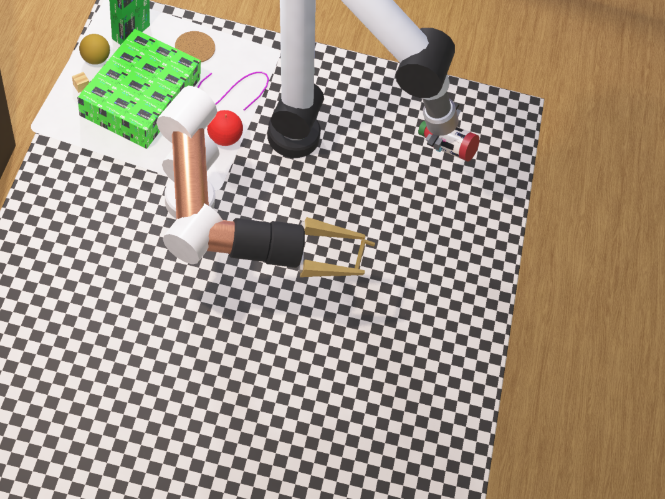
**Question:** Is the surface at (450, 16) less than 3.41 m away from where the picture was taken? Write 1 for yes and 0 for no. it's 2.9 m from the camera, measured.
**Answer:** 1

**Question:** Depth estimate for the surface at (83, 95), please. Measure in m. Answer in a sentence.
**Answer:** The surface at (83, 95) has a depth from the camera of 1.82 m.

